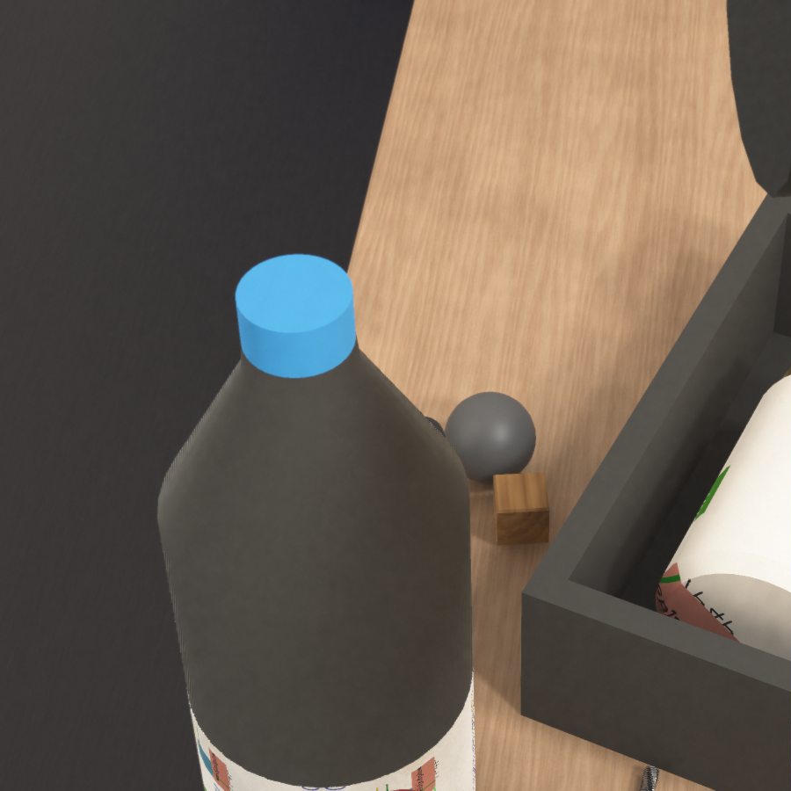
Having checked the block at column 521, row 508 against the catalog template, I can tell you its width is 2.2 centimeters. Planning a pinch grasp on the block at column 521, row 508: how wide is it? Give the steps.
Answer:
True size: about 2.2 cm, as given
There's nothing to calculate: the width is 2.2 cm.
